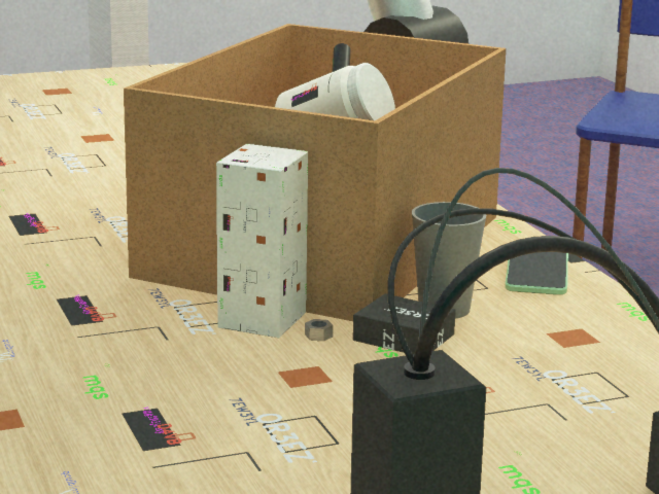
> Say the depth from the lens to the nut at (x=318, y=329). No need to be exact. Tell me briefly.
Around 155 cm.
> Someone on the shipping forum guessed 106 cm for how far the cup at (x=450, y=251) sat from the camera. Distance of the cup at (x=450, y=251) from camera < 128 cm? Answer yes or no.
No
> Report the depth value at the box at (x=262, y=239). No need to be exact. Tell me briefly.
Close to 153 cm.
